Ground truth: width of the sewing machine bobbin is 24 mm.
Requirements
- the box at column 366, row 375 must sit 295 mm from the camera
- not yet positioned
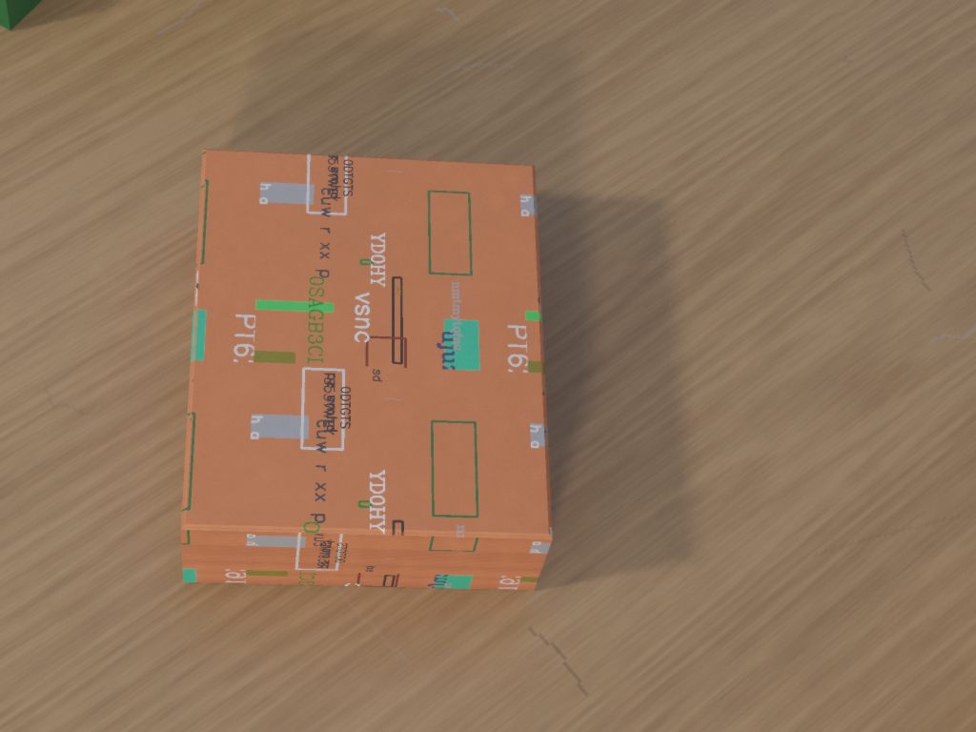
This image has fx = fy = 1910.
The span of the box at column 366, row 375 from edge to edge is 70 mm.
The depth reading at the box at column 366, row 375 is 376 mm.
